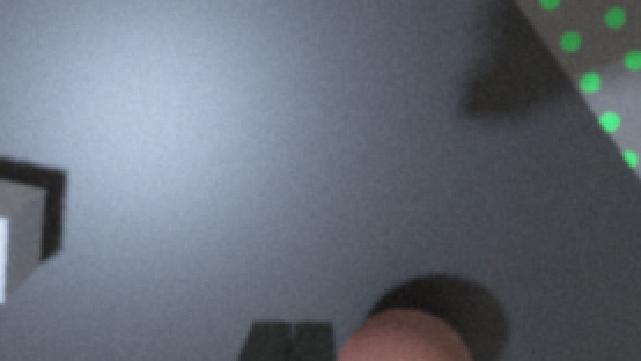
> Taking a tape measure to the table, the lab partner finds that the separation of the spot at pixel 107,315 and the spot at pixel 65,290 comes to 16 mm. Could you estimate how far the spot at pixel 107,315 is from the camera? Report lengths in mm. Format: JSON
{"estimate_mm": 266}
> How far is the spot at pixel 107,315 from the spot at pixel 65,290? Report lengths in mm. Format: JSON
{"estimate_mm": 16}
